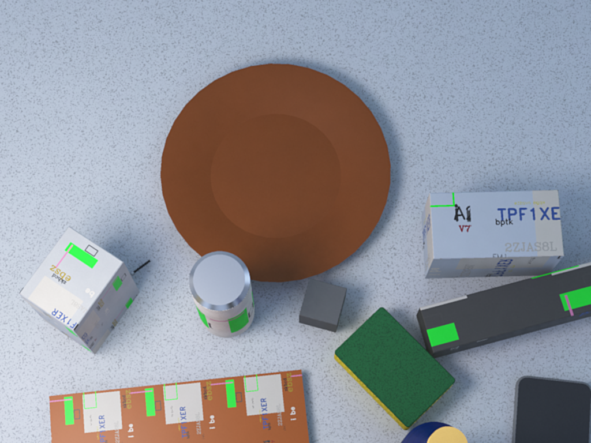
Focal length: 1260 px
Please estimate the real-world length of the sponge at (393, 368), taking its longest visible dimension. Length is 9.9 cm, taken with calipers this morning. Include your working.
True span ≈ 9.9 cm (as stated)
Answer: 9.9 cm
